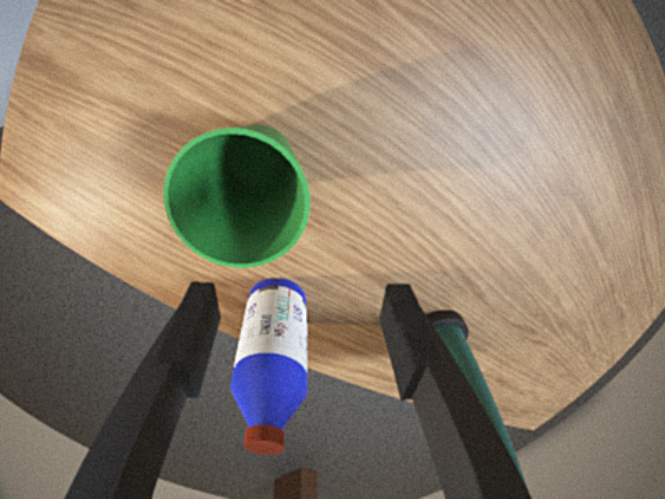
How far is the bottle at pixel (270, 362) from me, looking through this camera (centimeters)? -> 22.5 cm
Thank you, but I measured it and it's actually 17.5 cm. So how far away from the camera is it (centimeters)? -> 17.5 cm
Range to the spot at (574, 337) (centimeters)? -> 35.6 cm
